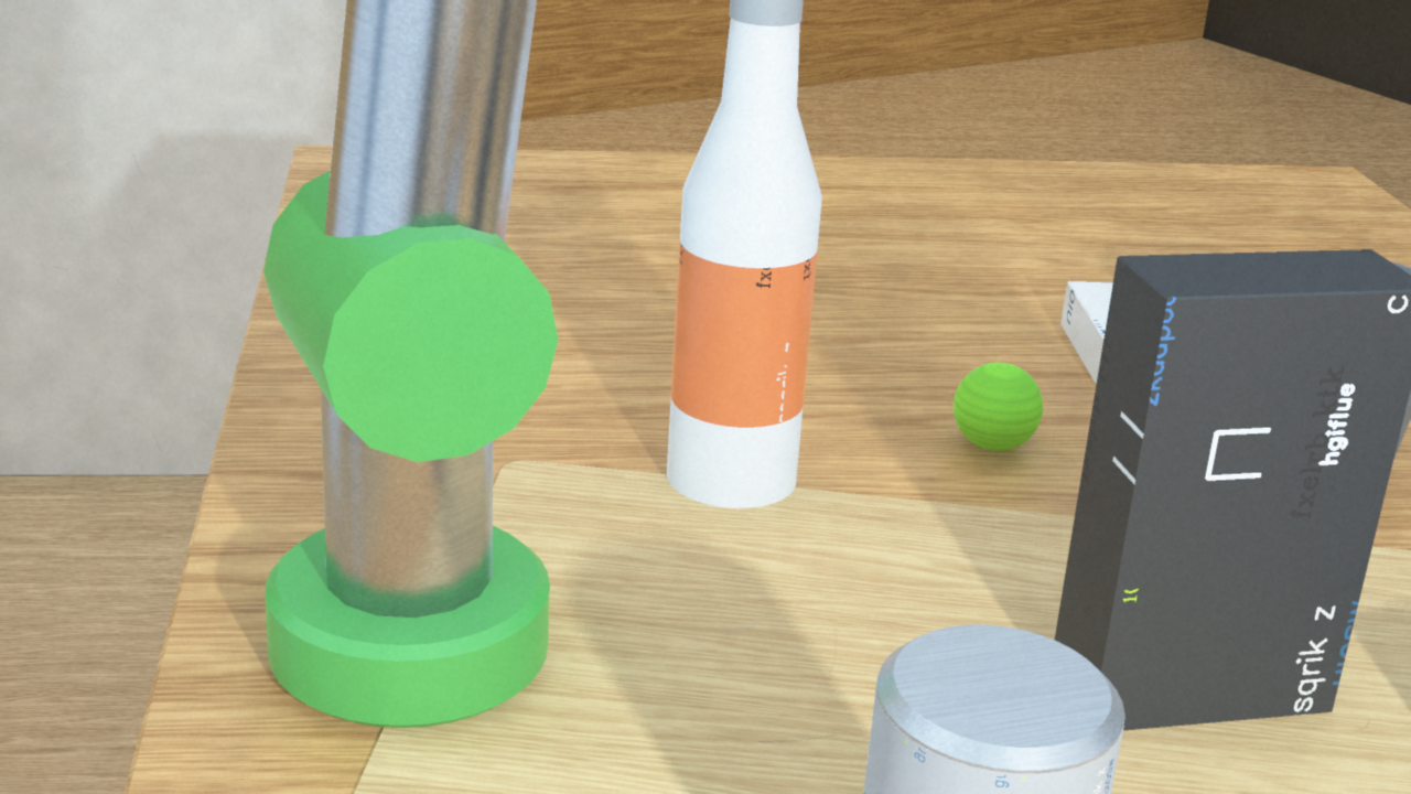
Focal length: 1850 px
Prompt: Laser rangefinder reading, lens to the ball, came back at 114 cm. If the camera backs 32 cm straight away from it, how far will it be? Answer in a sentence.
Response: Going by the figure you gave, it's 146 cm.

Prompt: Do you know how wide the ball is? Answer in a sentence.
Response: Edge to edge, the ball spans 5.4 cm.

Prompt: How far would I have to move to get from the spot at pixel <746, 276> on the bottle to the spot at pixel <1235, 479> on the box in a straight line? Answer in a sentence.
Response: Taking depth into account, the spot at pixel <746, 276> on the bottle and the spot at pixel <1235, 479> on the box are 29.8 cm apart.

